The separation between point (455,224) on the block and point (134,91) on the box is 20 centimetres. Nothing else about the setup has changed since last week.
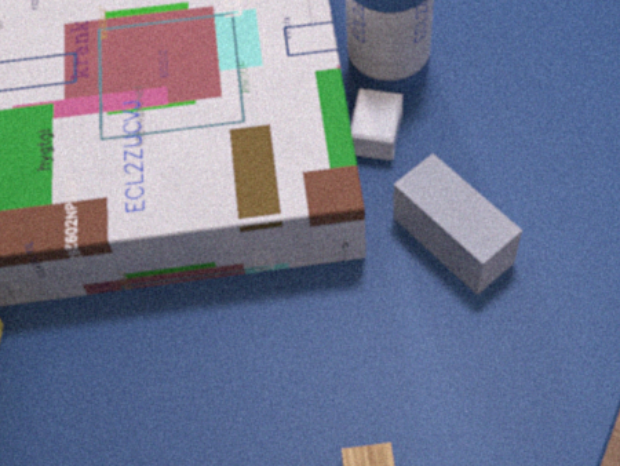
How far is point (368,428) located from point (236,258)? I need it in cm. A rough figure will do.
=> 12 centimetres
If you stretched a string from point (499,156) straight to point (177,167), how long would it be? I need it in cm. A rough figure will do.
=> 20 centimetres
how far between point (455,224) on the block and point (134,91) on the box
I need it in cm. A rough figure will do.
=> 20 centimetres
